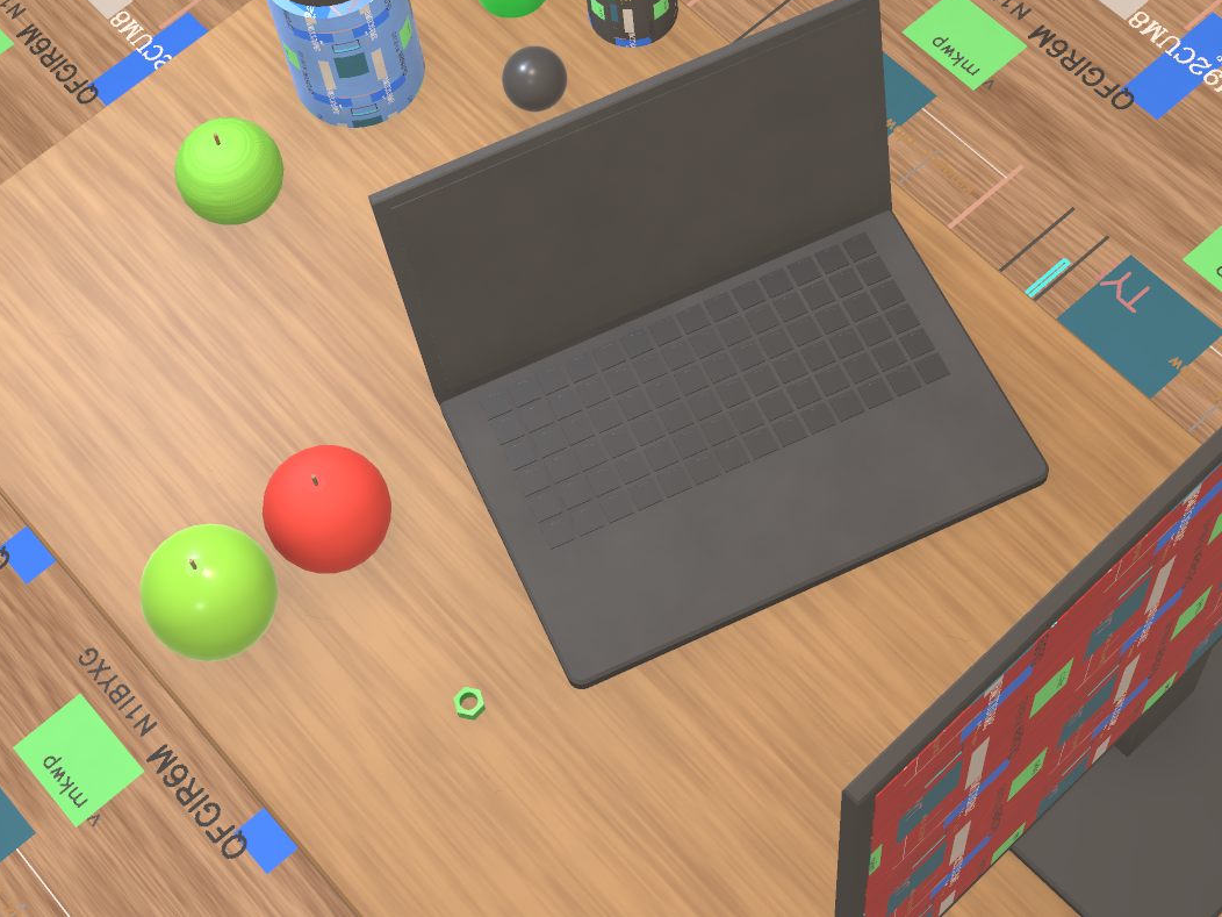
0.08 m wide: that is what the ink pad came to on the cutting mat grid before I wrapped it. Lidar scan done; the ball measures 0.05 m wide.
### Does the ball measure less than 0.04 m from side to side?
no

